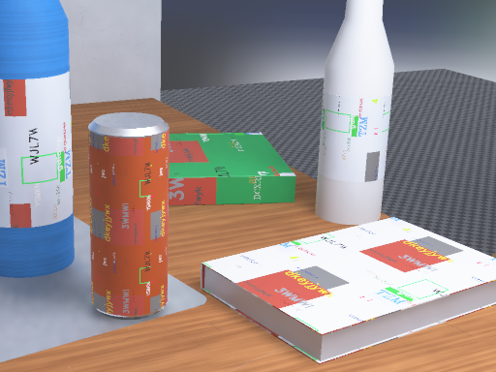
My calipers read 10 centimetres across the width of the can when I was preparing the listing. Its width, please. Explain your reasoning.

Real size = 10.0 cm, as given
Answer: 10.0 cm
